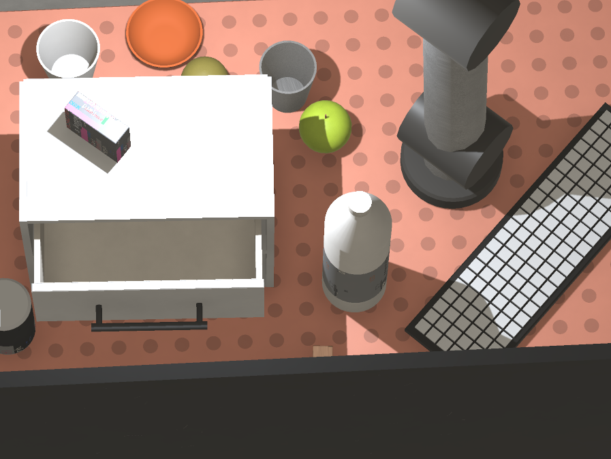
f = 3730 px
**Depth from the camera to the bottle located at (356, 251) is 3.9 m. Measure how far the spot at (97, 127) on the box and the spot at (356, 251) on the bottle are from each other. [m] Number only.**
0.3

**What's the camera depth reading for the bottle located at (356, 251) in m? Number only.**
3.9

